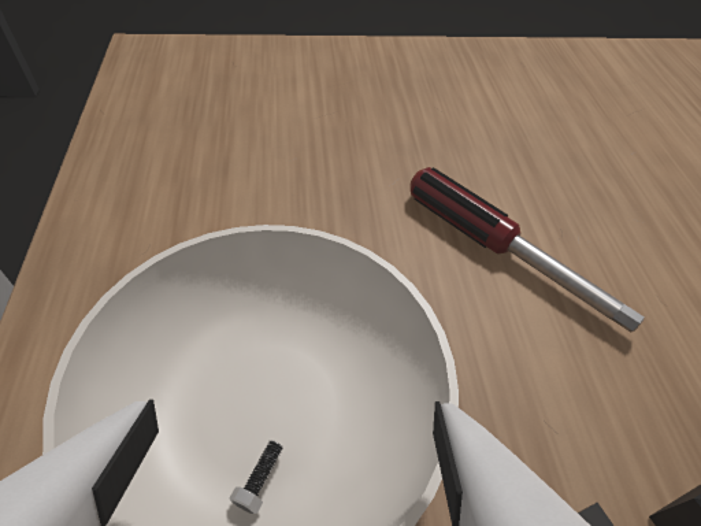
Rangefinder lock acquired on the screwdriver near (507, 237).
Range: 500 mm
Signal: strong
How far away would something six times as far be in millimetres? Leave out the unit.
3000

